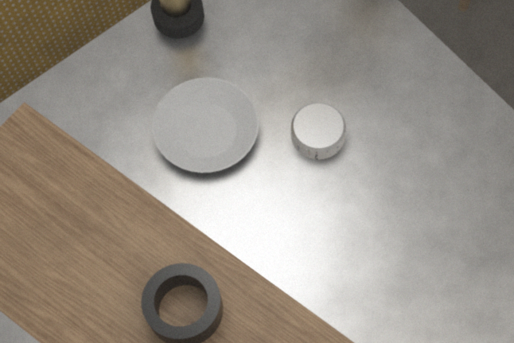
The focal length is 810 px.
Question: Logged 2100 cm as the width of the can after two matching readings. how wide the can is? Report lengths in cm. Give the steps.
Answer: 2100 cm can't be right, so I'll go by the picture.
Distance: about 124.0 cm
Endpoints: (291, 131), (345, 131)
Span in pixels = 345 - 291 = 54 px
True span = distance * span in pixels / focal length = 124.0 * 54 / 810 = 8.3 cm
